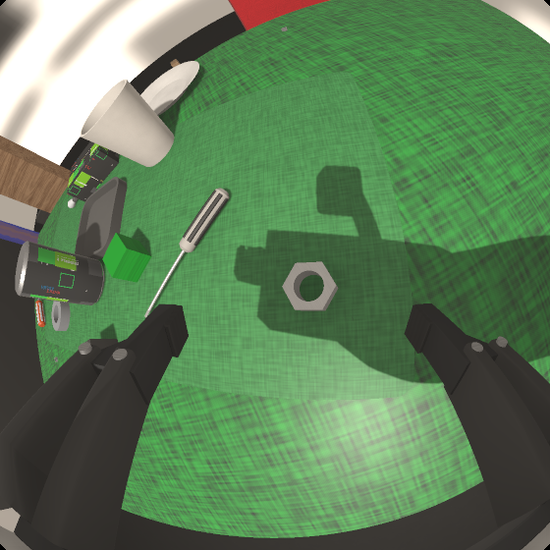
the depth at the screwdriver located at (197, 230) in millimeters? 203
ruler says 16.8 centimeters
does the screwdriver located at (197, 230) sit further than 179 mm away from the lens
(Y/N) N.
